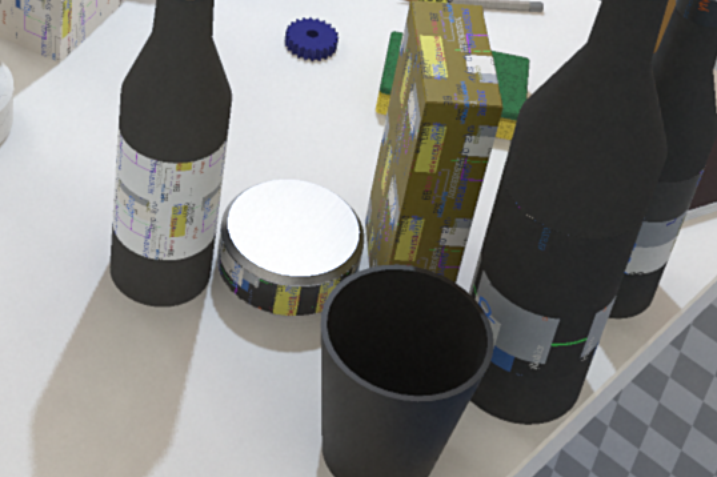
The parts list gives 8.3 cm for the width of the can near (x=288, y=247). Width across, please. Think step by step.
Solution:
Actual size = 8.3 cm (your figure)
So the width is 8.3 cm.
